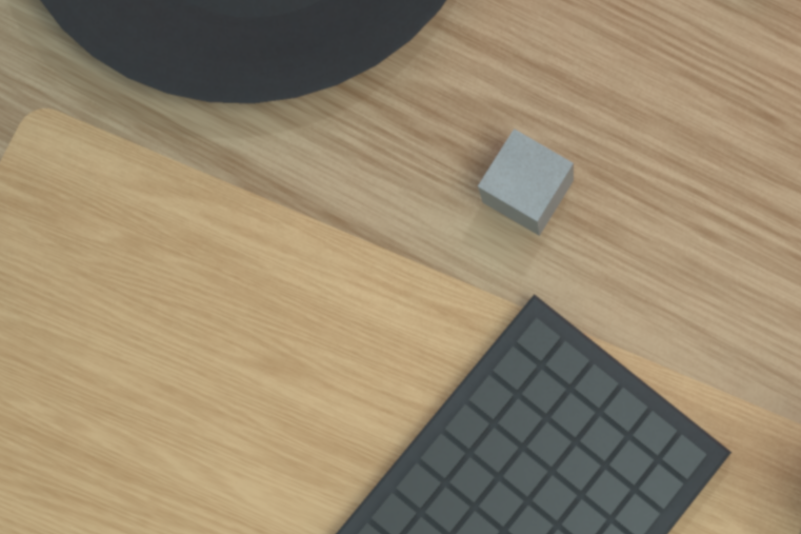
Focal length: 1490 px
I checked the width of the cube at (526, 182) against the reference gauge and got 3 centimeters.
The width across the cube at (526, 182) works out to 3 centimeters.
